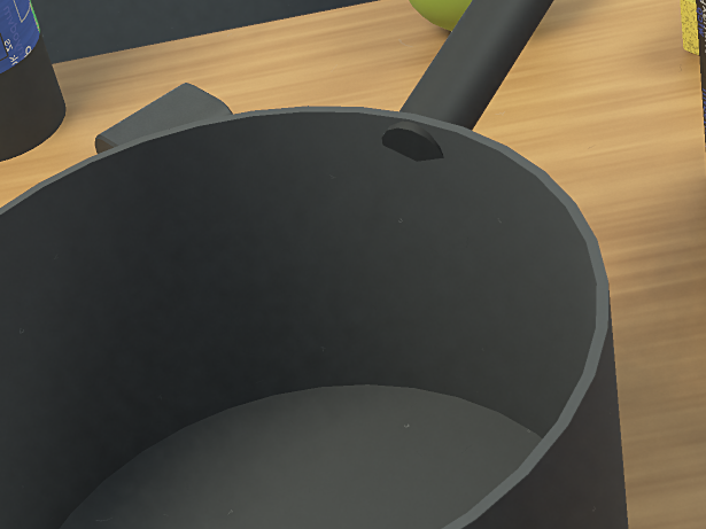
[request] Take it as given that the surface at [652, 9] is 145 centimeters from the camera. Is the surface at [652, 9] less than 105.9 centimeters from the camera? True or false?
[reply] False
